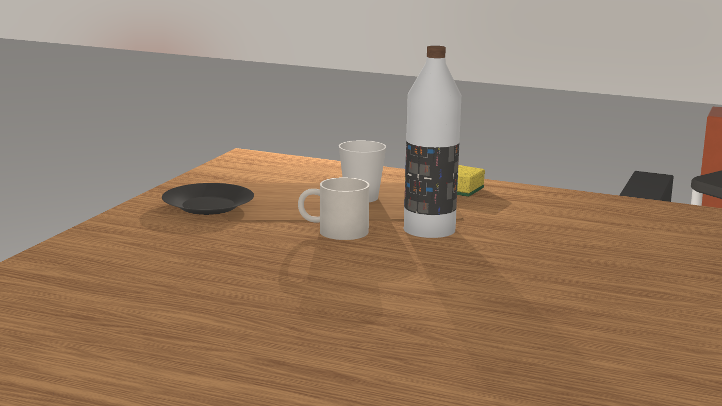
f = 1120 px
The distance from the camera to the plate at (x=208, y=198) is 2.02 m.
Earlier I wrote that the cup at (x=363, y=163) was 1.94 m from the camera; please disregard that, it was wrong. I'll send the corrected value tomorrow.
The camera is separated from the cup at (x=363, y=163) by 1.99 m.
